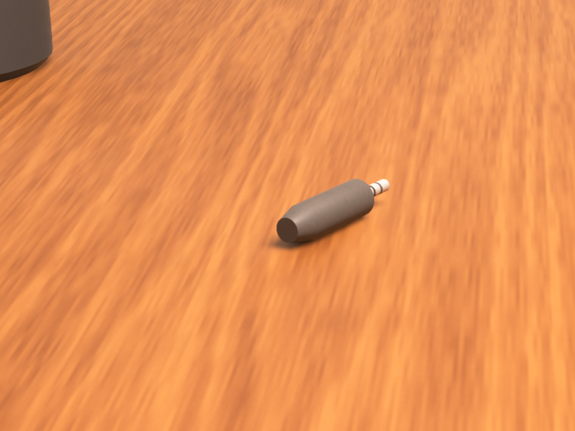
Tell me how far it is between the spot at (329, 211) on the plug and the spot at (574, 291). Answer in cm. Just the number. 7.8
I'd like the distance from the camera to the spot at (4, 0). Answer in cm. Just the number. 73.7
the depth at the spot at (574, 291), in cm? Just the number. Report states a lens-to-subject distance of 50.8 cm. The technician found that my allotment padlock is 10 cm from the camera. 50.8
